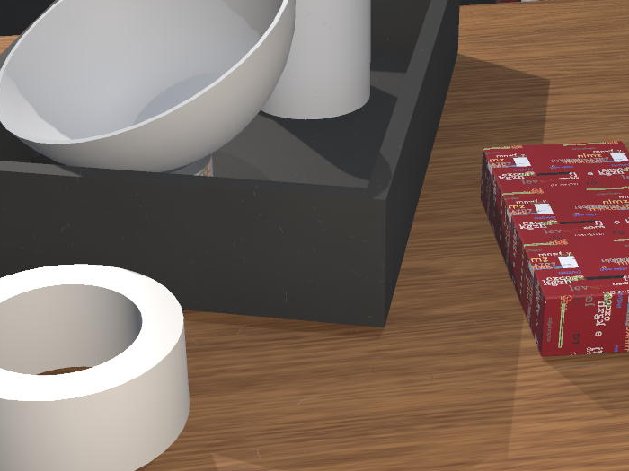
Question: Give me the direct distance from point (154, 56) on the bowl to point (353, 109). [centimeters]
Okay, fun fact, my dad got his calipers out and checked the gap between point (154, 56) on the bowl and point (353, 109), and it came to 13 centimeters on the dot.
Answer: 13

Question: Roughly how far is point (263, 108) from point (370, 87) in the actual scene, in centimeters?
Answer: 6.9

